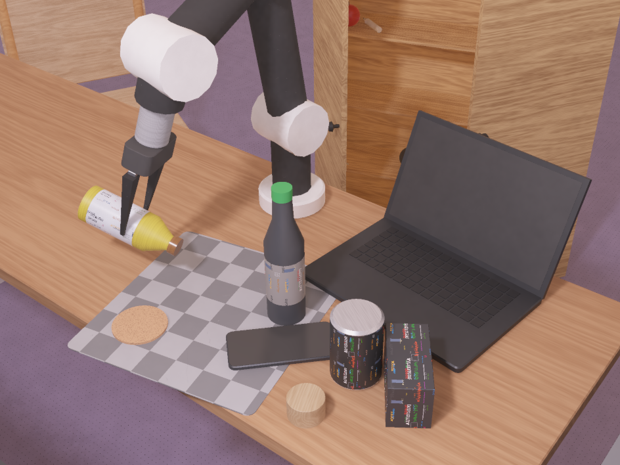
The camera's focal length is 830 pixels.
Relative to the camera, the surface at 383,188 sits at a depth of 2.808m.
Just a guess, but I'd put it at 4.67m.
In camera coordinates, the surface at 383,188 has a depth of 2.808m.
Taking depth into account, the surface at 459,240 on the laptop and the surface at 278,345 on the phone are 0.371m apart.
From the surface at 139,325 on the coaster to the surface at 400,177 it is 0.517m.
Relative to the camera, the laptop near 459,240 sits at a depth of 1.378m.
